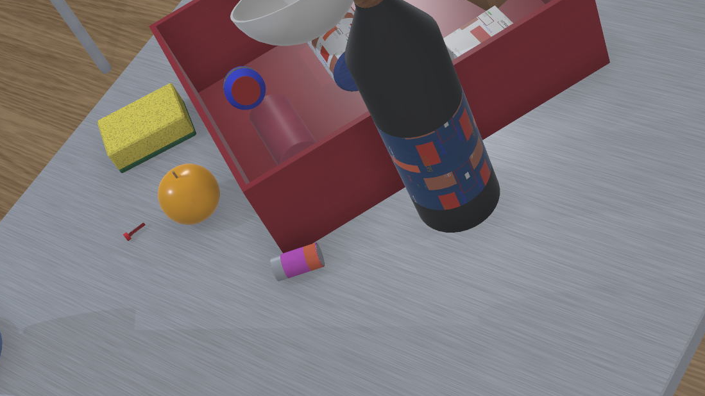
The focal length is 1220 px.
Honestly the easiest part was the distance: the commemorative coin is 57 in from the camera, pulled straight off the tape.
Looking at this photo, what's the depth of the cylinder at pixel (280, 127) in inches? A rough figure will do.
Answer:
52 in
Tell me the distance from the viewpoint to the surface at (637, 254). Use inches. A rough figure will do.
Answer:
45 in
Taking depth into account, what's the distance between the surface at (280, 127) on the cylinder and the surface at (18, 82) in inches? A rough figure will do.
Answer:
79 in
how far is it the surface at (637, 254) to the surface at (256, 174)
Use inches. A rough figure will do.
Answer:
17 in
